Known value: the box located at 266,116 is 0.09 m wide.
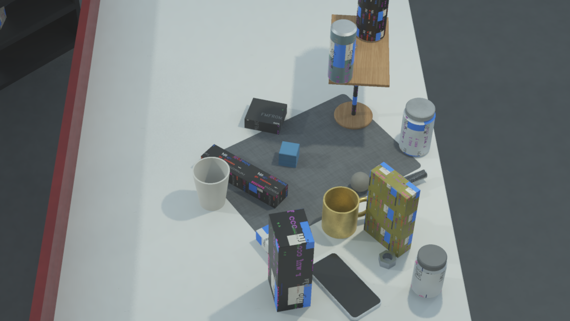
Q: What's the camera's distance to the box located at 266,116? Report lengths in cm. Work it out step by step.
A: Real size ≈ 9.0 cm (given)
Edge pixels: (247, 112), (284, 119)
Size in the image = √((284 - 247)² + (119 - 112)²) = 38 px
Focal length ≈ 1020 px
Depth = focal length · real size / size in the image = 1020 · 9.0 / 38 = 241.6 cm
